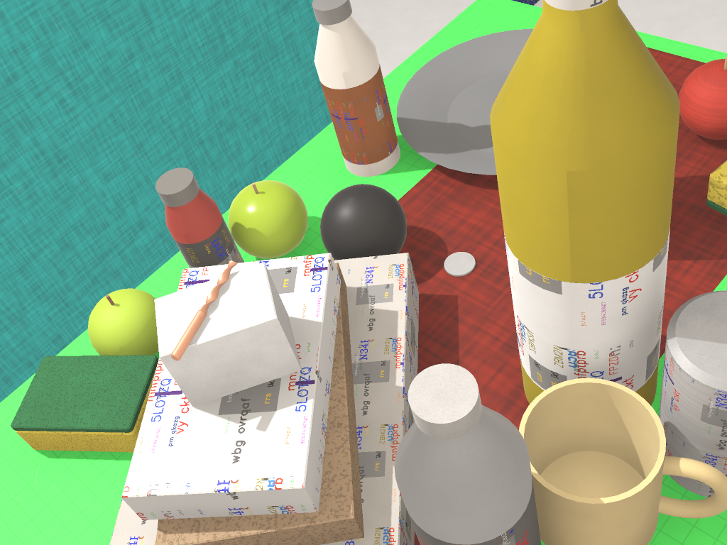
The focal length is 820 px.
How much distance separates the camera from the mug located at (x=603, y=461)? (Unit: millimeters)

about 514 mm

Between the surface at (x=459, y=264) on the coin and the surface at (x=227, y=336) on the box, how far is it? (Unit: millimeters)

about 259 mm

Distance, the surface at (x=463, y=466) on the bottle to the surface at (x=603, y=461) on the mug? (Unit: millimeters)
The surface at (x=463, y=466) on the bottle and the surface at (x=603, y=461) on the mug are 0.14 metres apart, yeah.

140 mm

